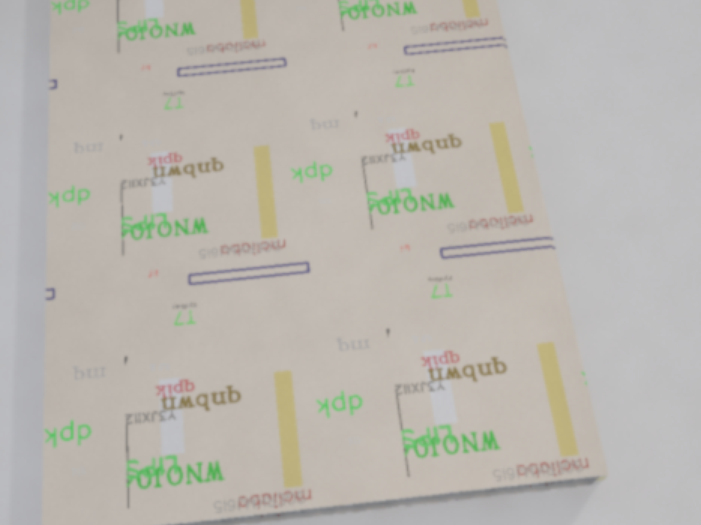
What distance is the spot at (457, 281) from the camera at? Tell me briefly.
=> Approximately 9.7 inches.
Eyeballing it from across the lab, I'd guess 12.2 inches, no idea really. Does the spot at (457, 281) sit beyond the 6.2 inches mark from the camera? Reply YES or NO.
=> YES
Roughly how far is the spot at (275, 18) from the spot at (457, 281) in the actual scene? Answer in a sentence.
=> I'd say 3.8 inches.
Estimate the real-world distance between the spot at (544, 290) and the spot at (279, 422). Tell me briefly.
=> Roughly 2.9 inches in a straight line.
